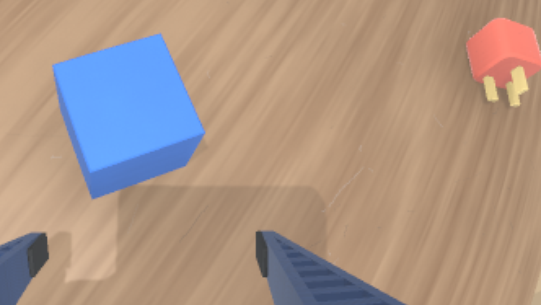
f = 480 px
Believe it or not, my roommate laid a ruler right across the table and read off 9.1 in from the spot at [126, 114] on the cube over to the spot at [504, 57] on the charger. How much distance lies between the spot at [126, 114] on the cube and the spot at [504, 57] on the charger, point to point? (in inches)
9.1
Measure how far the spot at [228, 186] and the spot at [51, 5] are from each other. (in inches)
5.2
